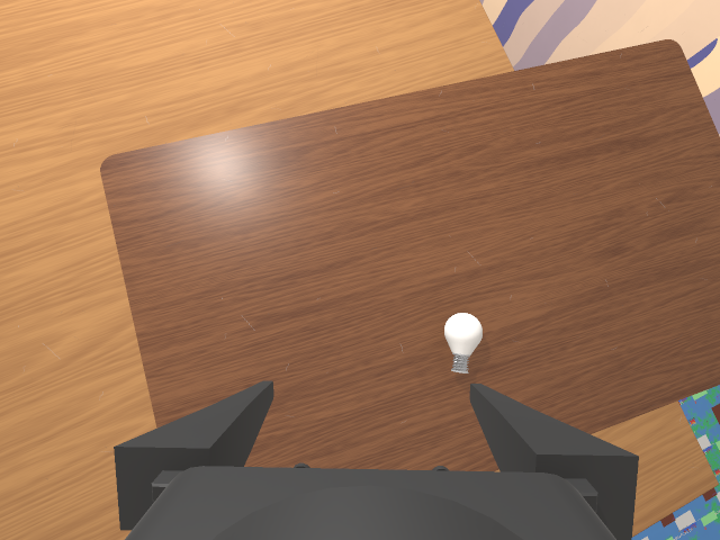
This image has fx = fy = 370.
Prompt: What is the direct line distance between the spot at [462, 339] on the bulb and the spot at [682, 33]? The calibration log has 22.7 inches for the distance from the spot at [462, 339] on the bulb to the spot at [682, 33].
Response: 22.7 inches

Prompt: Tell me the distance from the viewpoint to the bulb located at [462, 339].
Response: 11.1 inches

